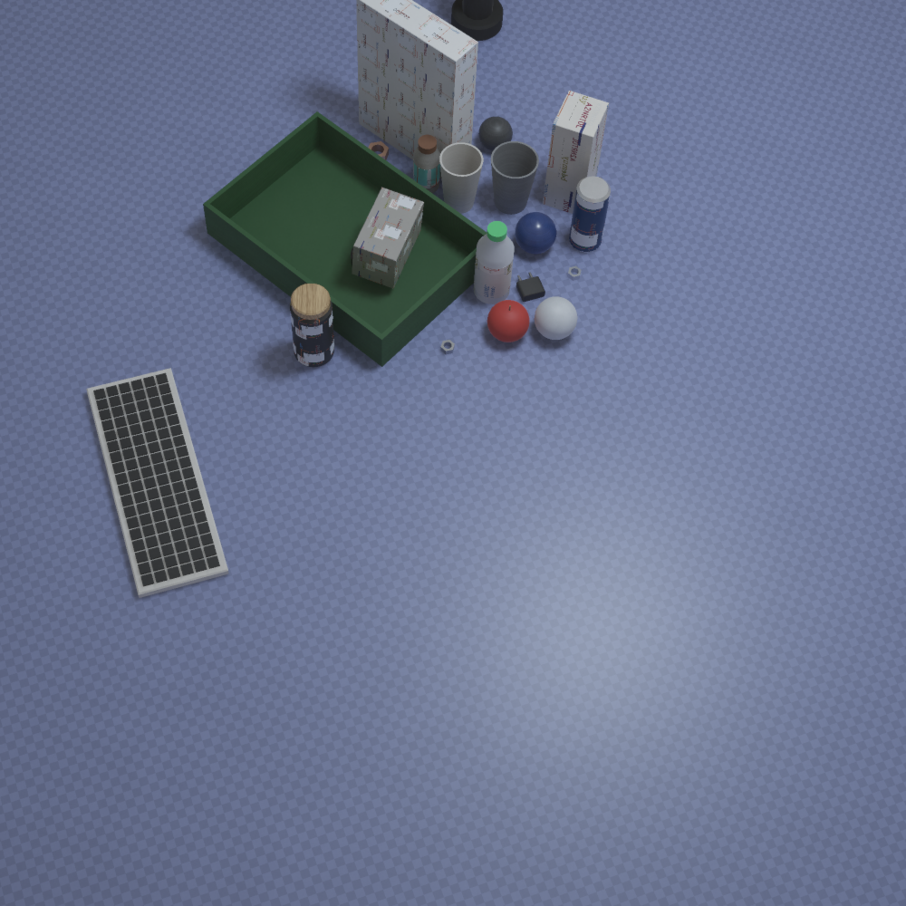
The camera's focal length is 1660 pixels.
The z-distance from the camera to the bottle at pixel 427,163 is 2.66 metres.
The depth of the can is 2.59 metres.
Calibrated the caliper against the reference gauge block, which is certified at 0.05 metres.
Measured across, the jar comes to 0.06 metres.
